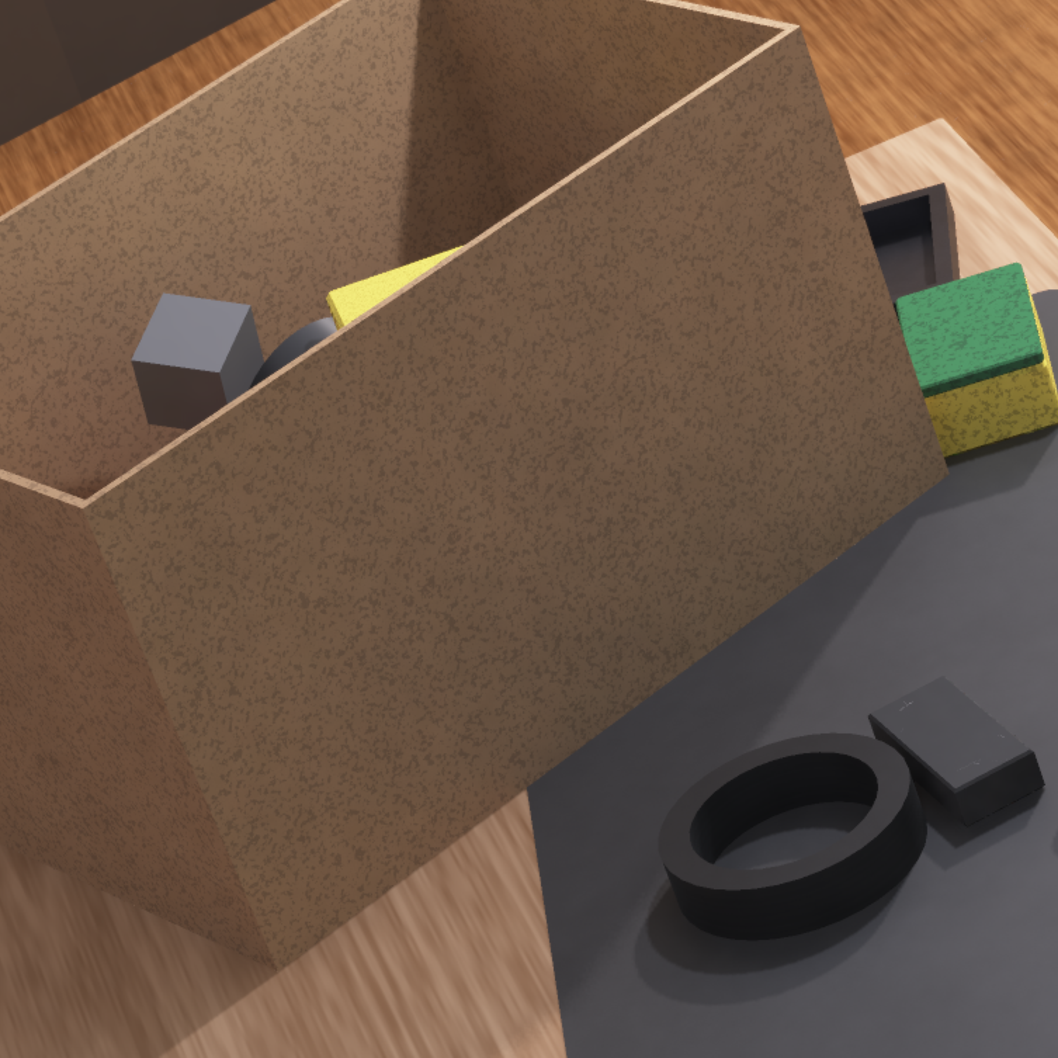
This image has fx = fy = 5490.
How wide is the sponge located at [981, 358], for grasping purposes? ~0.06 m.
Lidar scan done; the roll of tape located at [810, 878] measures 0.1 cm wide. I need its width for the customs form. It looks closer to 0.1 m, so I'd double-check that 0.1 cm.
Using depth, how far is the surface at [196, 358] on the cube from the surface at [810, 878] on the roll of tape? ~0.4 m.
